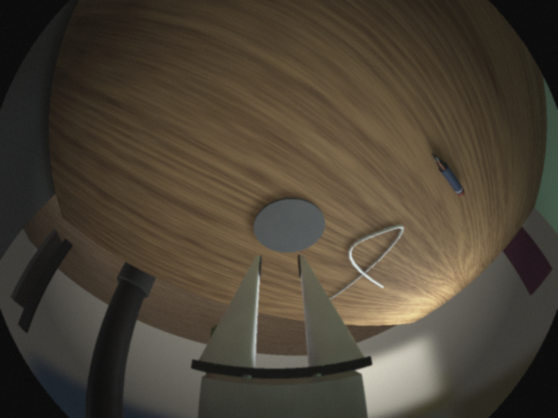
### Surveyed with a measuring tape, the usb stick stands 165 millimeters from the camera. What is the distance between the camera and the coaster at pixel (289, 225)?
It's about 214 millimeters away.

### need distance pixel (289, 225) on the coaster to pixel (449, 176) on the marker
That's roughly 224 millimeters.

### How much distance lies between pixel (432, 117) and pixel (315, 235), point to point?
roughly 204 millimeters

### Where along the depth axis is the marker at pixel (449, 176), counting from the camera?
I'd say 164 millimeters.

